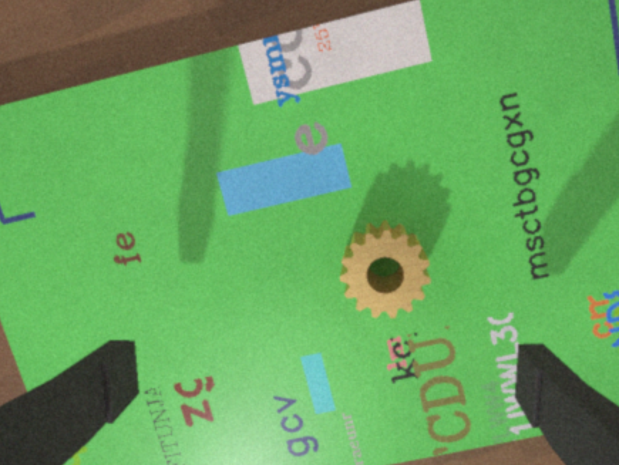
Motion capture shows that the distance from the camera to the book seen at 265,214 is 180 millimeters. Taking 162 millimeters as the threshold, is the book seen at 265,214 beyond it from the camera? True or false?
True
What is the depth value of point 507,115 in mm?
160
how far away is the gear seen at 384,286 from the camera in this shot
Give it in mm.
166
